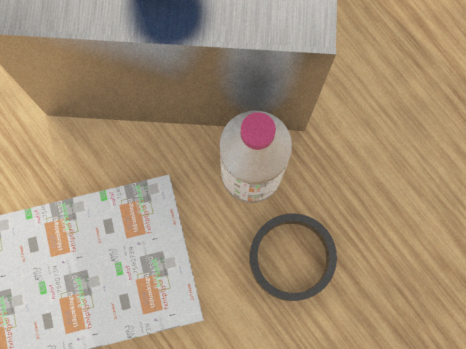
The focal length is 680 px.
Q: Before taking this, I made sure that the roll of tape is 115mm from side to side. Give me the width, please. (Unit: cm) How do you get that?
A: Real span ≈ 11.5 cm (as stated)
There's nothing to calculate: the width is 11.5 cm.
